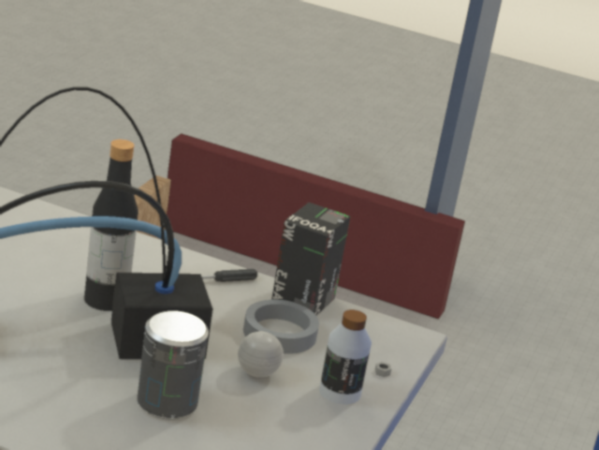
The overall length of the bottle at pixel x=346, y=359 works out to 0.12 meters.
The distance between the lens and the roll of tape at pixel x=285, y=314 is 1.9 meters.
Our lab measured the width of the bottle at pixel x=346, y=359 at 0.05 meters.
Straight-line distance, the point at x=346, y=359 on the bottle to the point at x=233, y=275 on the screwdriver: 0.3 meters.
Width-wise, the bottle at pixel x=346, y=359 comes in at 0.05 meters.
